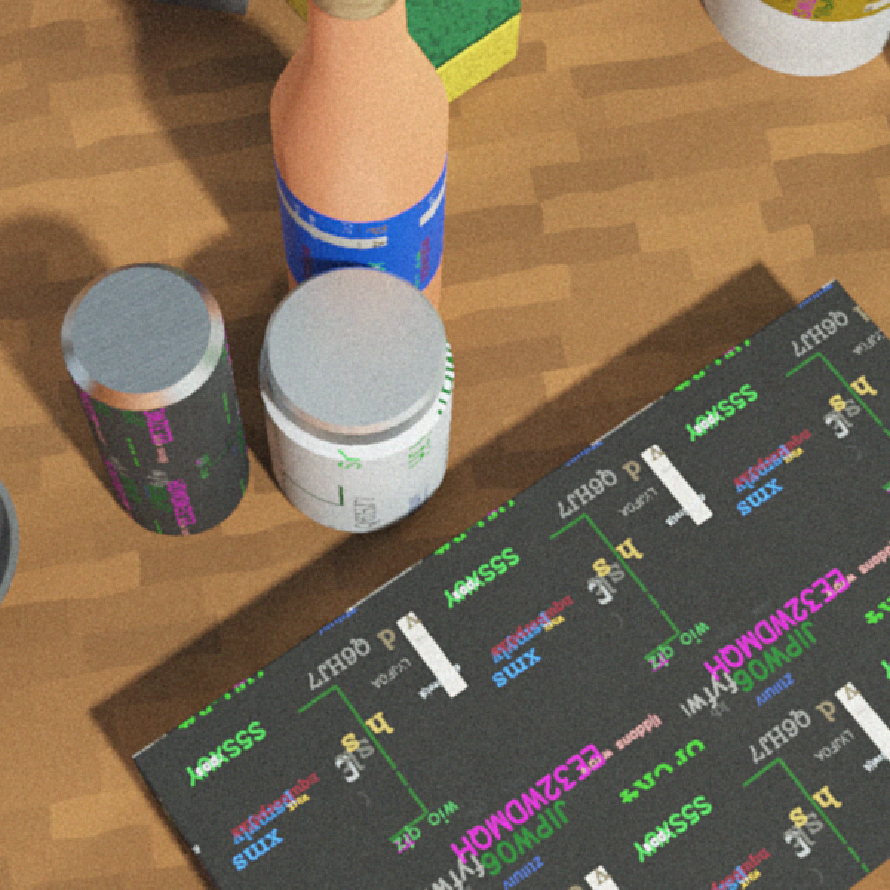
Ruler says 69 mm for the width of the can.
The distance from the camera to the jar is 892 mm.
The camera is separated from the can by 847 mm.
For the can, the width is 69 mm.
